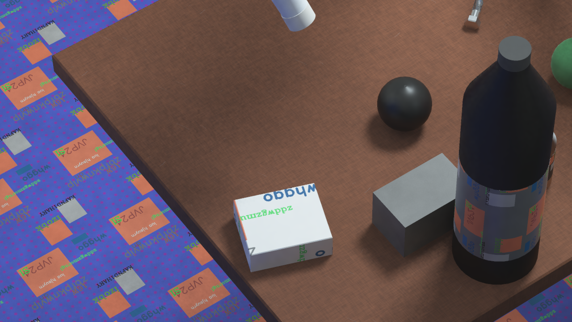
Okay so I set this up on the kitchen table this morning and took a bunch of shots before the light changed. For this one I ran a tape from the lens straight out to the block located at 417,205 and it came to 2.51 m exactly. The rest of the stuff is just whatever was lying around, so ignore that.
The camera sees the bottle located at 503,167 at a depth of 2.35 m.
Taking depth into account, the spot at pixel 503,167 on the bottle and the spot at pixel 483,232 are 0.12 m apart.
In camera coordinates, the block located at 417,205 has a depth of 2.51 m.
